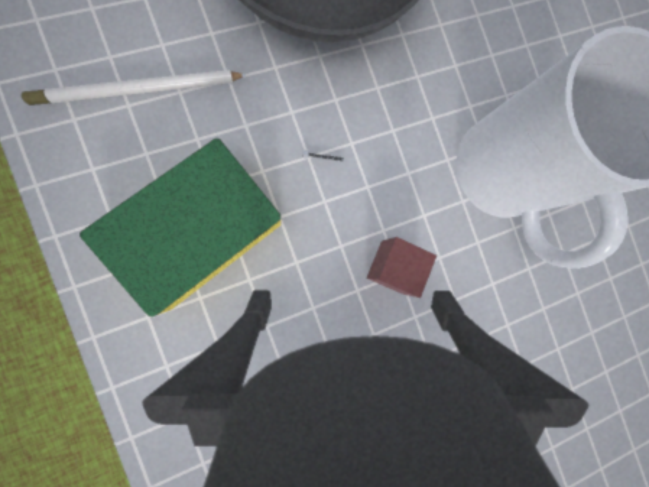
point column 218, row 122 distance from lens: 19.3 cm.
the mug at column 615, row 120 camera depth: 17.4 cm.
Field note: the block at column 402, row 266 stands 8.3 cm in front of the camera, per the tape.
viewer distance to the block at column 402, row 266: 8.3 cm.
